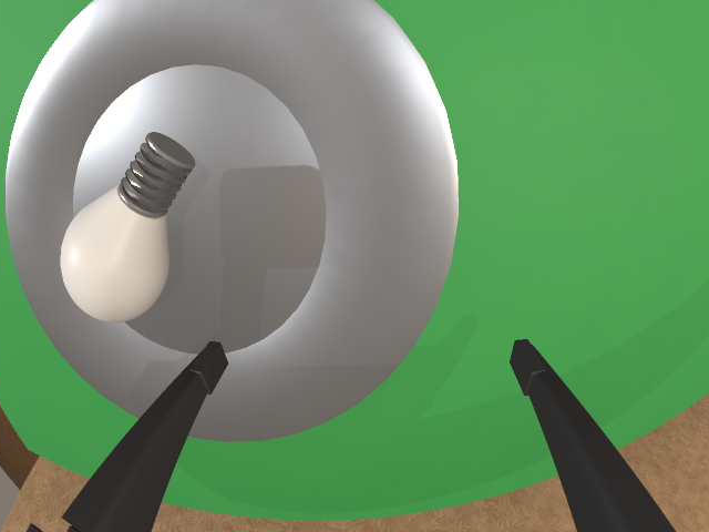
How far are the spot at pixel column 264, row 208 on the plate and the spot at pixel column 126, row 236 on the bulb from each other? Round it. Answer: 4 cm.
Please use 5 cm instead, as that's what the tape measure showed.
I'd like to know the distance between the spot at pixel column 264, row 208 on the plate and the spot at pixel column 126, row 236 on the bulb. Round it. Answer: 5 cm.
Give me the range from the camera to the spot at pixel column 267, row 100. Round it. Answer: 10 cm.
